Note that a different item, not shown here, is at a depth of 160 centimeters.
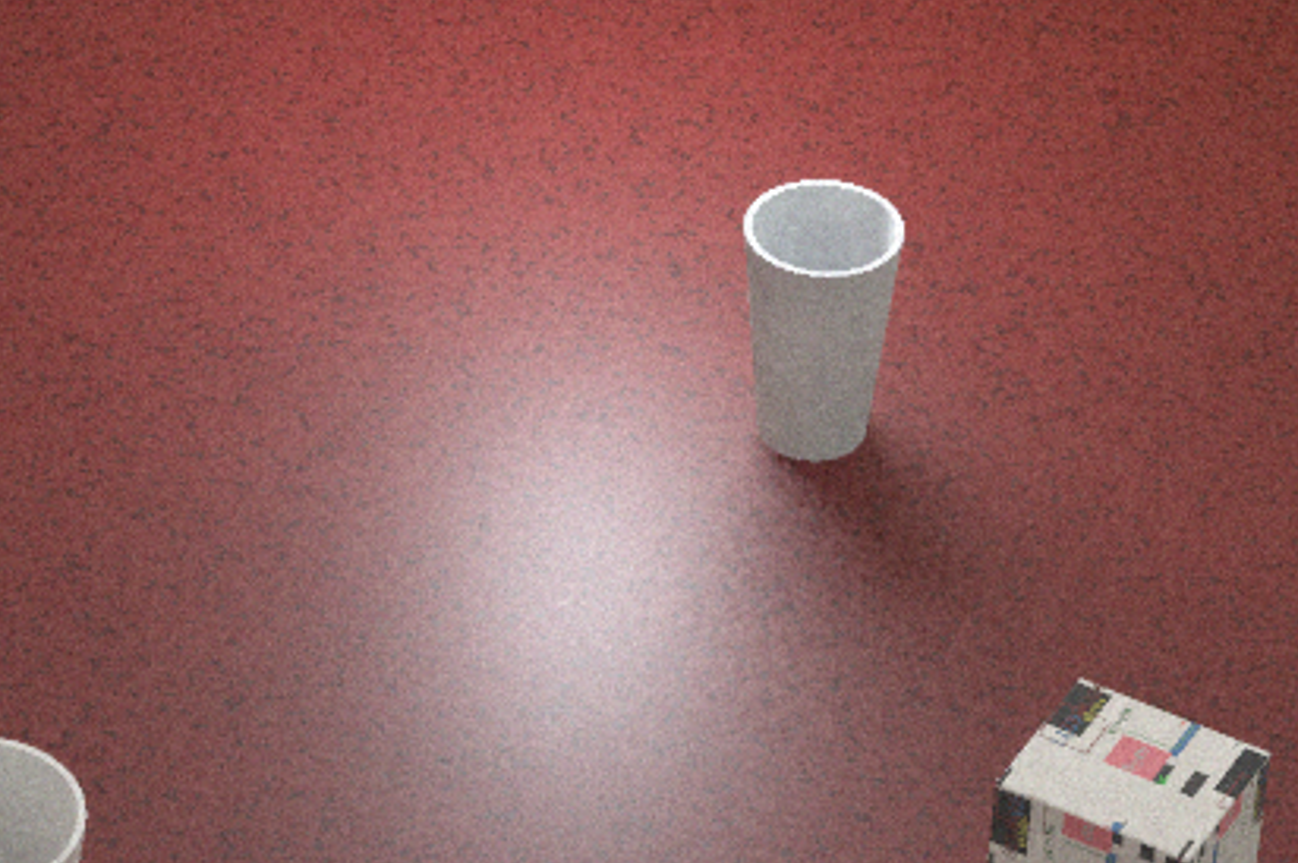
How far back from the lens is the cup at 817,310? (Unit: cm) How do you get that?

Physical size ≈ 12.1 cm
Opposite edges: (823, 181), (823, 458)
Size in the image = 458 − 181 = 277 px
Focal length ≈ 5740 px
Depth = focal length × physical size ÷ size in the image = 5740 × 12.1 ÷ 277 = 250.7 cm
